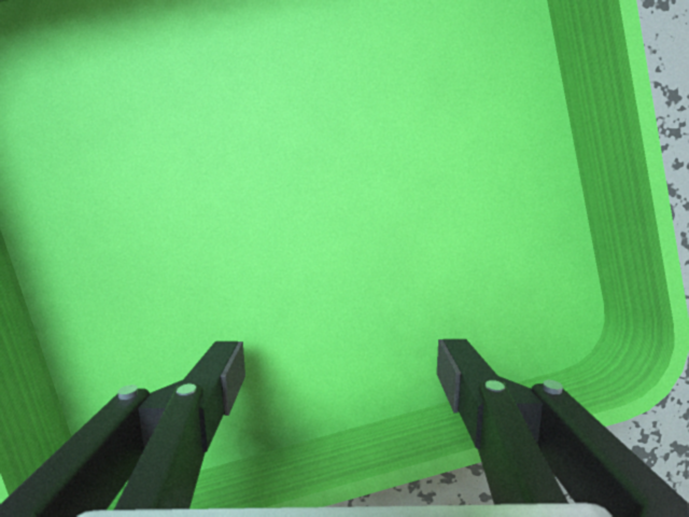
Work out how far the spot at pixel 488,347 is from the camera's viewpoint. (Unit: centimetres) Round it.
16 cm, roughly.
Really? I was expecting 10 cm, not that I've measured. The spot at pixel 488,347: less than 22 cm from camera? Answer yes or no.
Yes.
